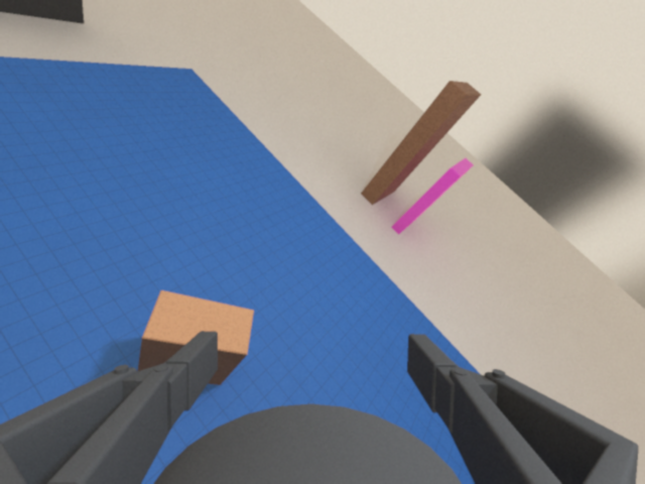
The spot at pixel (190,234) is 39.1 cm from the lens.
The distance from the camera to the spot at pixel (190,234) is 39.1 cm.
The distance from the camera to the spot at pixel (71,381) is 25.1 cm.
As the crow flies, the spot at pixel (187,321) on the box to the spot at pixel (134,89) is 48.2 cm.
